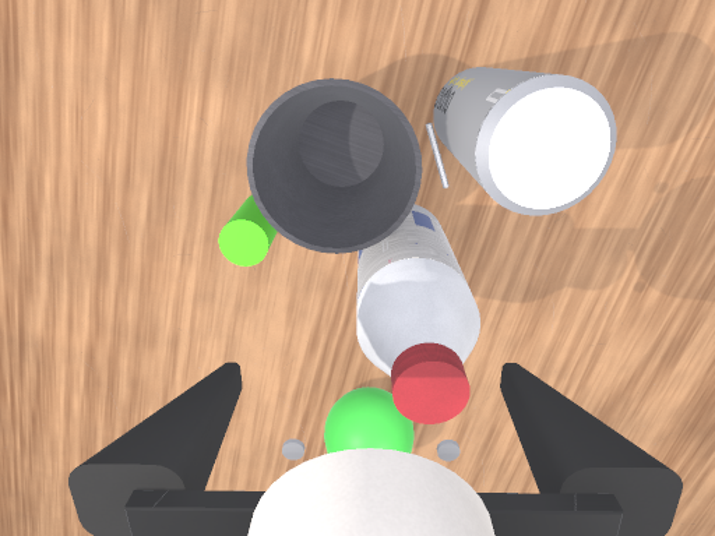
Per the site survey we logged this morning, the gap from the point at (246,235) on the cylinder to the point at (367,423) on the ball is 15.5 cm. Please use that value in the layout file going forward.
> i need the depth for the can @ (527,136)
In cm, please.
The can @ (527,136) has a depth from the camera of 18.2 cm.
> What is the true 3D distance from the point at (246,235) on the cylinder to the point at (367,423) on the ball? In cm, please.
Between the point at (246,235) on the cylinder and the point at (367,423) on the ball, the distance is 15.5 cm.
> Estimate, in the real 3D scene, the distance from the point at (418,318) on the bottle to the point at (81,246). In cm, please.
In the real scene, the point at (418,318) on the bottle and the point at (81,246) are separated by 26.1 cm, point to point.
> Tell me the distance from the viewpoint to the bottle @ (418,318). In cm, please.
The depth of the bottle @ (418,318) is 20.9 cm.
